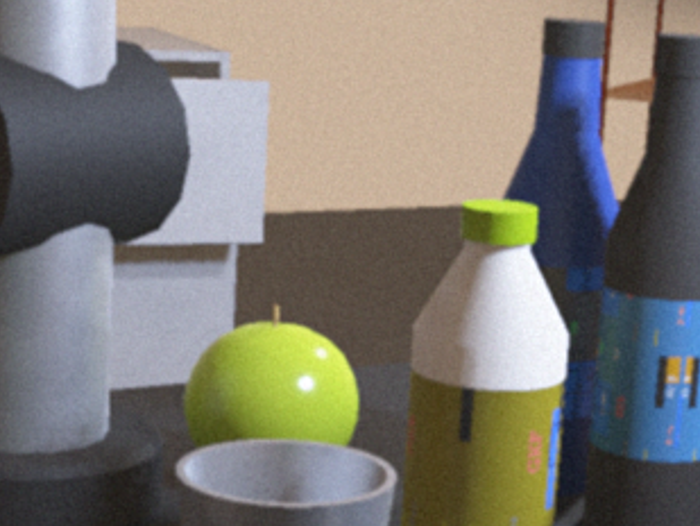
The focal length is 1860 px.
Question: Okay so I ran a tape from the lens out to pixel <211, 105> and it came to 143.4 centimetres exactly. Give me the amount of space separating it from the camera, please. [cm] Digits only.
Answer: 143.4

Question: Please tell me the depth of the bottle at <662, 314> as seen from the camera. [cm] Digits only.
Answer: 69.5

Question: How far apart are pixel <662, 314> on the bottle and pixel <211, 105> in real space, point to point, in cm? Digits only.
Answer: 78.4

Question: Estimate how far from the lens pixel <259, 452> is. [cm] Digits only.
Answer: 56.2

